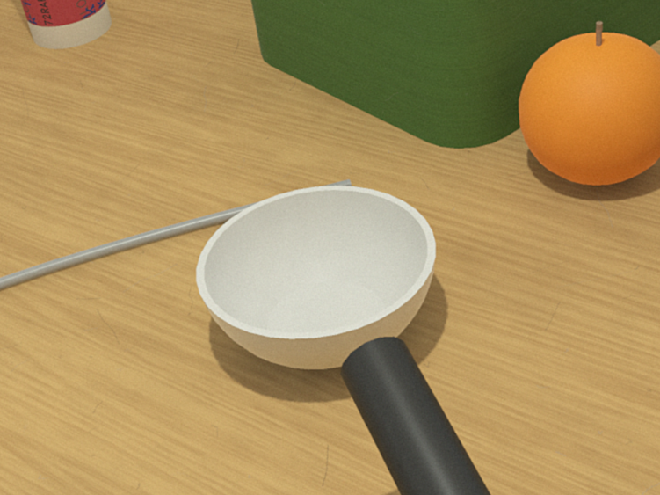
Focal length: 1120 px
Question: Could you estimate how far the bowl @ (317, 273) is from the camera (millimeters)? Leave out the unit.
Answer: 466

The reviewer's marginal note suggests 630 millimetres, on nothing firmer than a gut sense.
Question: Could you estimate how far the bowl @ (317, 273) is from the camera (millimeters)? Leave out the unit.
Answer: 466

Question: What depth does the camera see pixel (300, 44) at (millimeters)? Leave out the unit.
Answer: 590

